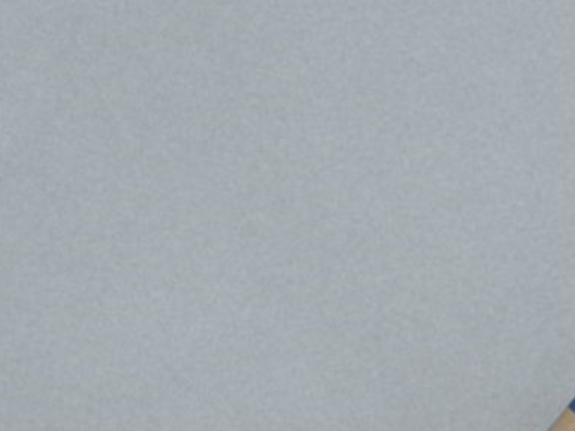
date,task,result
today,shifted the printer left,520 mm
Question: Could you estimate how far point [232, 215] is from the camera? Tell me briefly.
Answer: 153 mm or so.

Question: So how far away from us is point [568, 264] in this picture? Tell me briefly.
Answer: Approximately 147 mm.

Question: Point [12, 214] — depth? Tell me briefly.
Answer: Somewhere near 159 mm.

